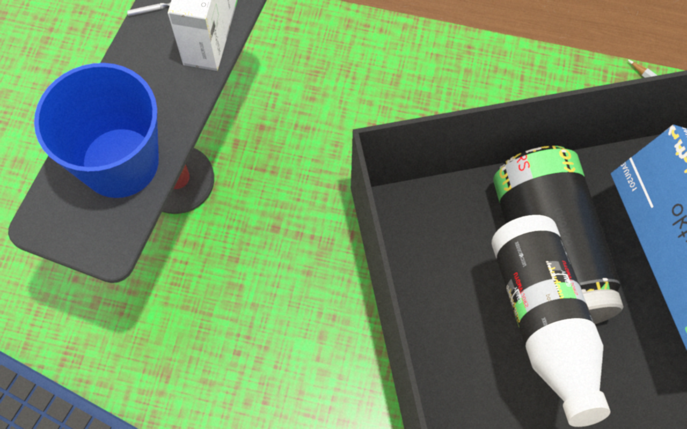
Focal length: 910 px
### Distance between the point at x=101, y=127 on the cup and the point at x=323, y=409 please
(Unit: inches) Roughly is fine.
12 inches

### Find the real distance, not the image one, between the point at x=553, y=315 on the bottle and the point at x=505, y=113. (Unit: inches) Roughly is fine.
7 inches

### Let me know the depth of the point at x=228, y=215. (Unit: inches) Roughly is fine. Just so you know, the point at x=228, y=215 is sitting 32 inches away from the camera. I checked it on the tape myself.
32 inches

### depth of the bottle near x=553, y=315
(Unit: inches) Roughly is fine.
25 inches

